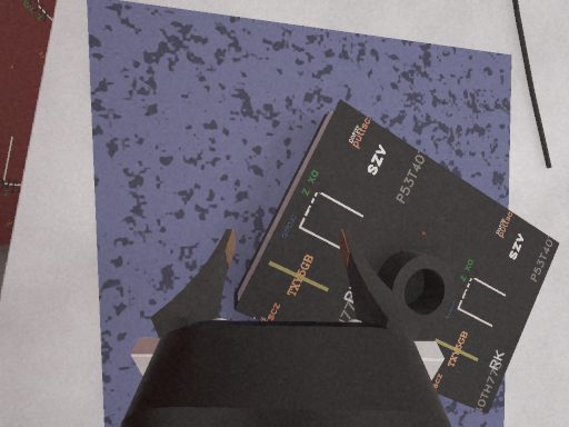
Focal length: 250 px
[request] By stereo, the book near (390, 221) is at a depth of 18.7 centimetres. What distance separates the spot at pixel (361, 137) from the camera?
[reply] 18 centimetres
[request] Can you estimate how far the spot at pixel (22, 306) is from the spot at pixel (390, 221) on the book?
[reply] 25.5 centimetres
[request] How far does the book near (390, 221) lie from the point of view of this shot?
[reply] 18.7 centimetres
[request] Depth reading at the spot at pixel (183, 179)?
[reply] 18.3 centimetres
